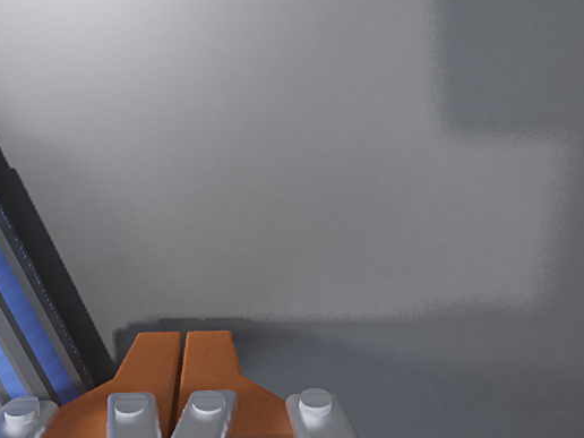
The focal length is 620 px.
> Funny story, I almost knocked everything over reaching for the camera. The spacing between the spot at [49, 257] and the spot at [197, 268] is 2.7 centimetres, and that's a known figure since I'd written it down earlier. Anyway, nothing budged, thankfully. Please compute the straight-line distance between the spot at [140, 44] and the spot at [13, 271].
Roughly 4.3 centimetres
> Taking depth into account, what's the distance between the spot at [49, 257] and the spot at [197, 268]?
2.7 centimetres
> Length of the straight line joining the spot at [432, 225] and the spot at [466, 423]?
Roughly 4.5 centimetres
